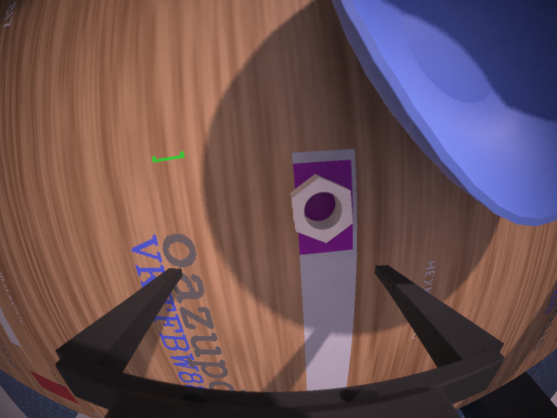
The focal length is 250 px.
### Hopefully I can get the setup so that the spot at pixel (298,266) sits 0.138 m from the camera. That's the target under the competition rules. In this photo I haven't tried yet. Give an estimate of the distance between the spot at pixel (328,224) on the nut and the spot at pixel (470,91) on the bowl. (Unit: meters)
0.111

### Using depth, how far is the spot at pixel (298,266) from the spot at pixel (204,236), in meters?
0.05

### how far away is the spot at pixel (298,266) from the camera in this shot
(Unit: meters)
0.13

